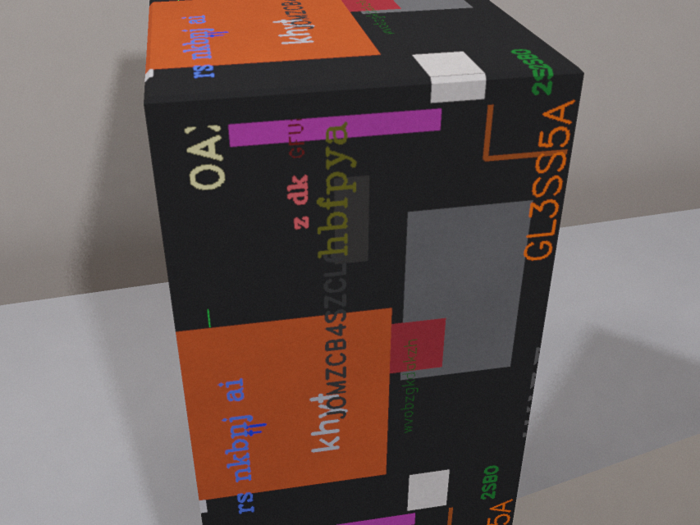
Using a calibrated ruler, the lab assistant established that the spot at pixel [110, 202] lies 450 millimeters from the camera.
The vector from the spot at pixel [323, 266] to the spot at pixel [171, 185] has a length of 29 millimeters.
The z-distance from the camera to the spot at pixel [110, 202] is 450 millimeters.
